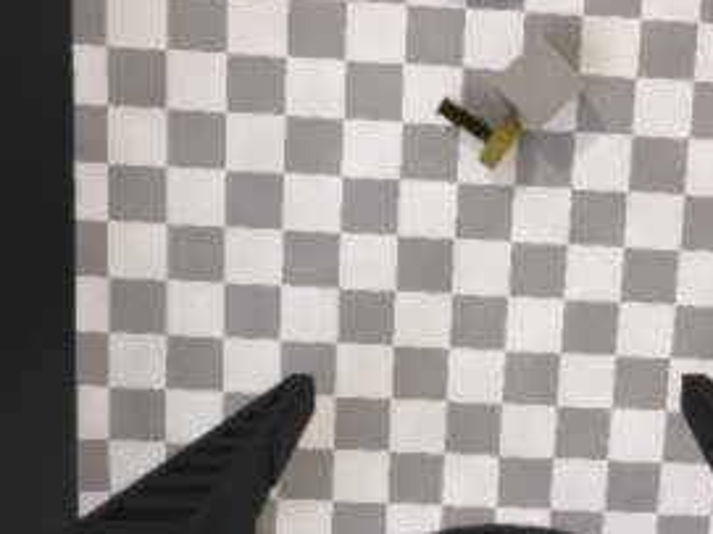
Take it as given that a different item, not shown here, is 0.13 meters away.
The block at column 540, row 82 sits 0.43 meters from the camera.
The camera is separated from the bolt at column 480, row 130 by 0.46 meters.
